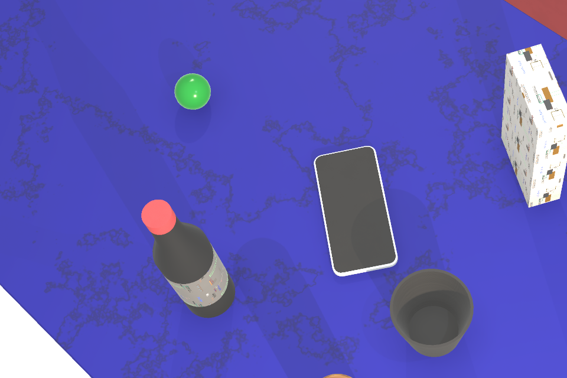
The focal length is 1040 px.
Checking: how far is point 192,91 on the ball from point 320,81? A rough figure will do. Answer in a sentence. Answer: In the real scene, point 192,91 on the ball and point 320,81 are separated by 16cm, point to point.
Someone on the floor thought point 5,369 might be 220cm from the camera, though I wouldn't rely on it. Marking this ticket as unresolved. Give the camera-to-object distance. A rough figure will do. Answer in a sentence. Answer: The range from the camera to point 5,369 is 219cm.
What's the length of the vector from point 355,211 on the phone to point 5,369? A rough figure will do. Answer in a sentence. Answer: Between point 355,211 on the phone and point 5,369, the distance is 124cm.
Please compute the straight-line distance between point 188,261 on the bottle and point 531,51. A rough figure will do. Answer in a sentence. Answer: The straight-line distance between point 188,261 on the bottle and point 531,51 is 41cm.
